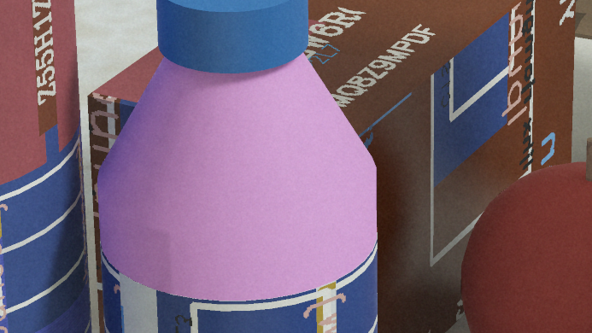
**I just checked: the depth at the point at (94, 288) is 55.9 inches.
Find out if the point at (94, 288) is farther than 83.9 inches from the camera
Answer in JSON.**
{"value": false}

